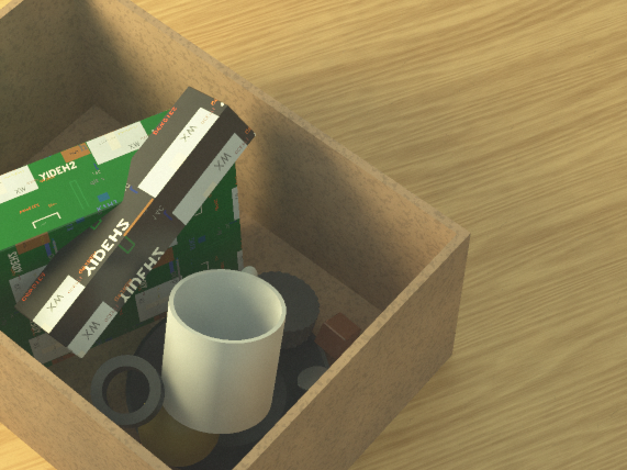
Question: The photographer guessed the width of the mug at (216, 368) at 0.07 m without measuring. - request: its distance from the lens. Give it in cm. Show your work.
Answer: True span ~ 7.5 cm
Edge pixels: (165, 342), (278, 354)
Apparent span = sqrt((278 - 165)**2 + (354 - 342)**2) = 114 px
Focal length ~ 1540 px
Distance = focal length * true span / apparent span = 1540 * 7.5 / 114 = 101.3 cm
